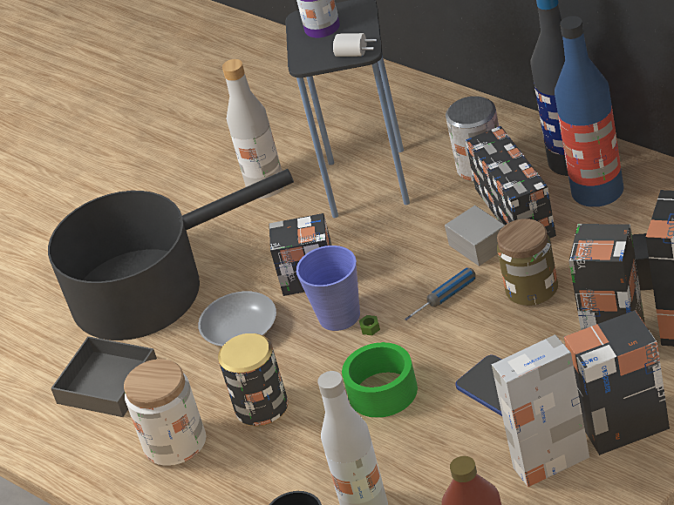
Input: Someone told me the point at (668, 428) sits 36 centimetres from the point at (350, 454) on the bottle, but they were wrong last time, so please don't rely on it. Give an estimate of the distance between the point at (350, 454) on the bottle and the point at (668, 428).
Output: 42 centimetres
